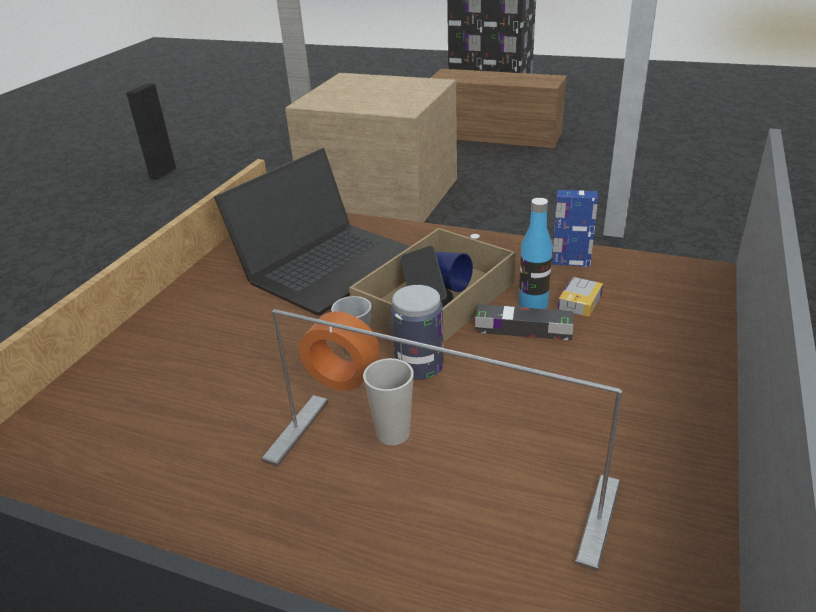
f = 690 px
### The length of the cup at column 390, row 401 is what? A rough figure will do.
Roughly 0.12 m at its longest.

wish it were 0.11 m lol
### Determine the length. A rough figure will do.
Around 0.12 m, longest side.

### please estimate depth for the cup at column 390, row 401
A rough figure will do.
Close to 0.92 m.

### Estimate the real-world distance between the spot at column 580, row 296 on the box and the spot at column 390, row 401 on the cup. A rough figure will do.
Around 0.61 m.

